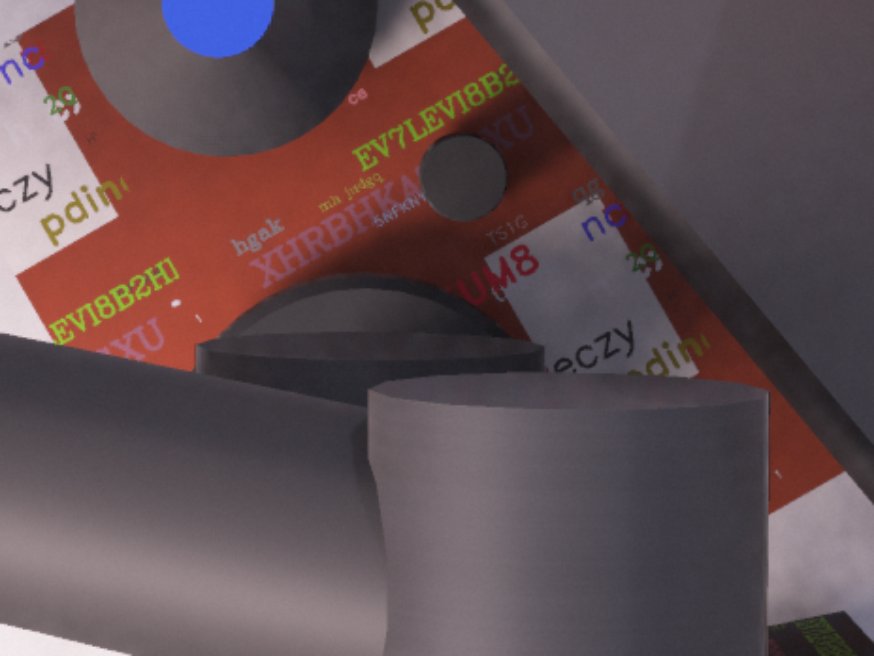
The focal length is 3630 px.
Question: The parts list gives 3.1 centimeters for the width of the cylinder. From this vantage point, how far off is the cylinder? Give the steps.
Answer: Actual span = 3.1 cm (from the question)
Opposite edges: (431, 144), (494, 207)
Span in pixels = sqrt((494 - 431)^2 + (207 - 144)^2) = 89 px
Distance from the camera = focal length * actual span / span in pixels = 3630 * 3.1 / 89 = 126.4 cm
